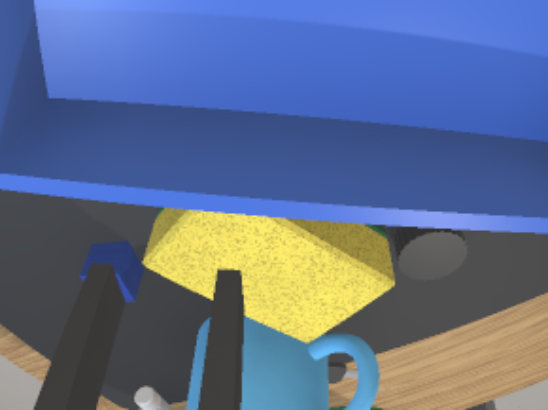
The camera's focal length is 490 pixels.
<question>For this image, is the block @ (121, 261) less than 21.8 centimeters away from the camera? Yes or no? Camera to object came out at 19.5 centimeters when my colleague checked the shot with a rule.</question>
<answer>Yes.</answer>
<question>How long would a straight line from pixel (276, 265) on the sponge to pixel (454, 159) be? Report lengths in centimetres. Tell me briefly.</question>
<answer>Straight line: 6.7 centimeters.</answer>
